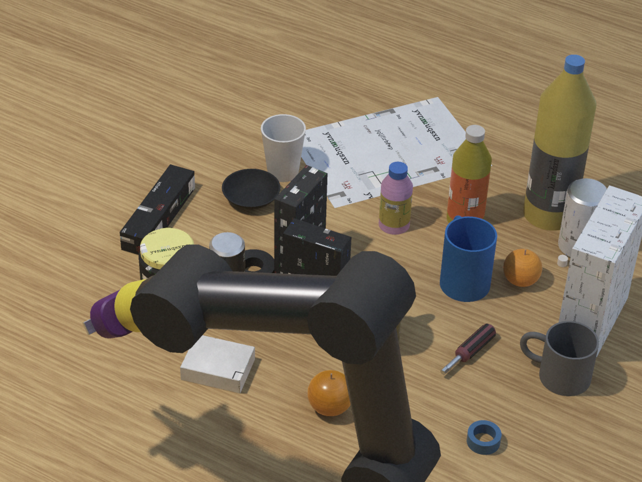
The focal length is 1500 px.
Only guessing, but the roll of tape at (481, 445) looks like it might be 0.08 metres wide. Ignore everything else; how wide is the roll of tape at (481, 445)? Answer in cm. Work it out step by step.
Distance ≈ 211.4 cm
Edge pixels: (467, 435), (500, 439)
Size in the image = √((500 − 467)² + (439 − 435)²) = 33 px
True size = distance × size in the image ÷ focal length = 211.4 × 33 ÷ 1500 = 4.7 cm
